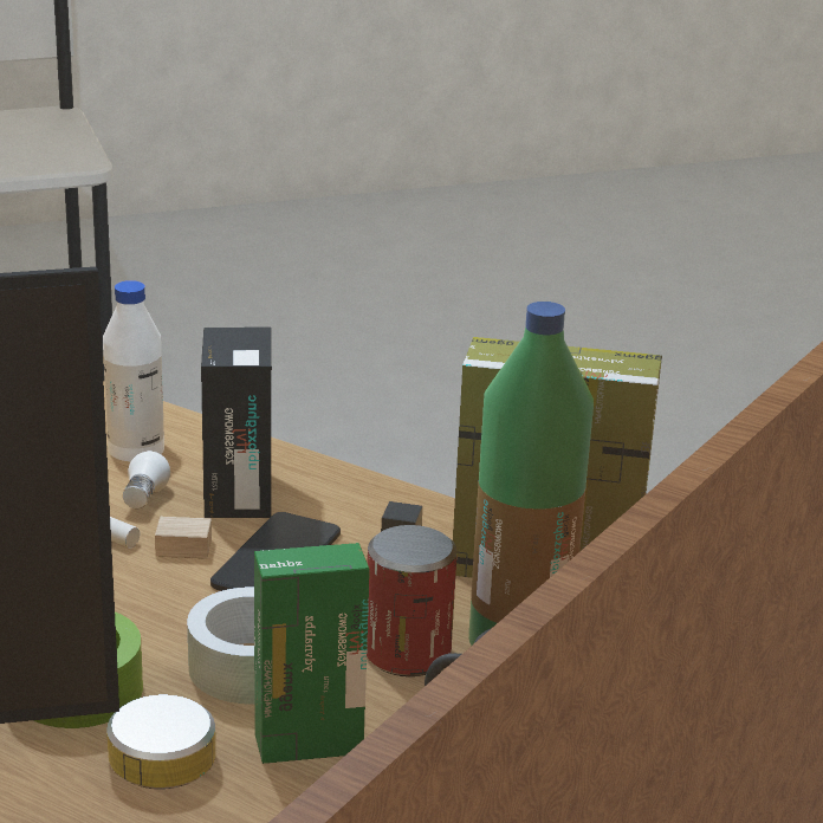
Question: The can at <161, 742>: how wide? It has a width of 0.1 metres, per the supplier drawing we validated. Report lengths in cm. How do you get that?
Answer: Actual span = 10.0 cm (from the question)
Answer: 10.0 cm
